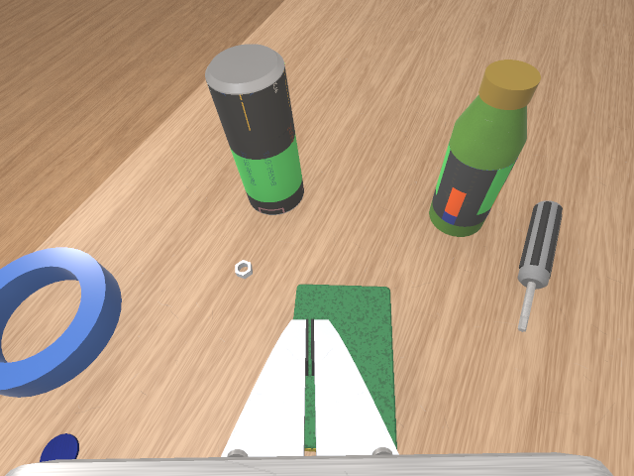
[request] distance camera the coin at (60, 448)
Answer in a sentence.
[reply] The range from the camera to the coin at (60, 448) is 24.2 centimetres.
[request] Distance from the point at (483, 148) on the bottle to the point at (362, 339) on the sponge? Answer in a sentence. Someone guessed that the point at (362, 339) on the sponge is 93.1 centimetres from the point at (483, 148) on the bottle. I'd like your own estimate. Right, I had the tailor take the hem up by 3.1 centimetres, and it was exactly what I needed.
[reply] The distance from the point at (362, 339) on the sponge to the point at (483, 148) on the bottle is 14.4 centimetres.
